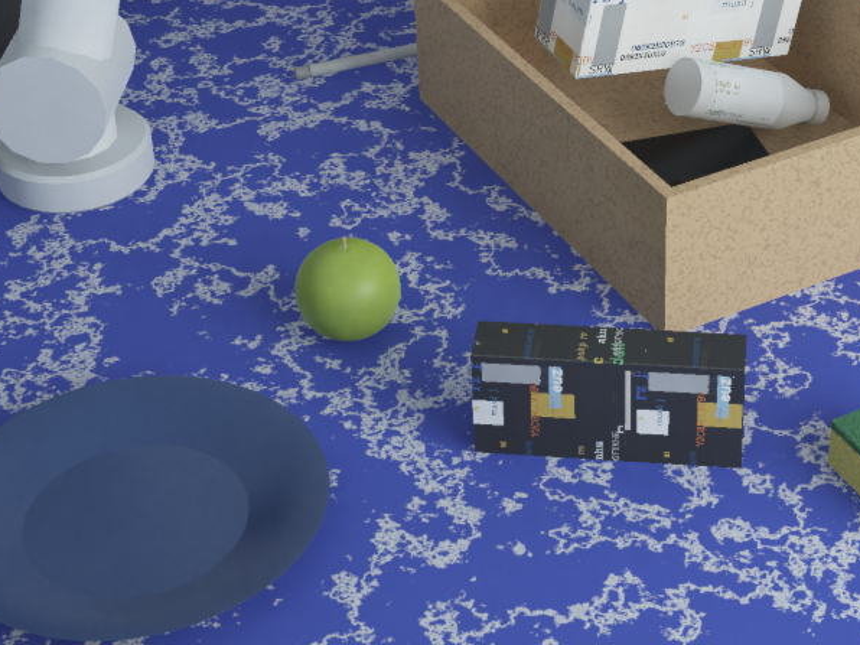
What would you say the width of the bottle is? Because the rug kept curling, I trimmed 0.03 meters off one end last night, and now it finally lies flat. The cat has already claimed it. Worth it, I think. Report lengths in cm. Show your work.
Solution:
Distance from the camera ≈ 165.6 cm
Opposite edges: (742, 124), (751, 69)
Size in the image = √((751 − 742)² + (124 − 69)²) = 56 px
Focal length ≈ 2060 px
Actual size = distance from the camera × size in the image / focal length = 165.6 × 56 / 2060 = 4.5 cm
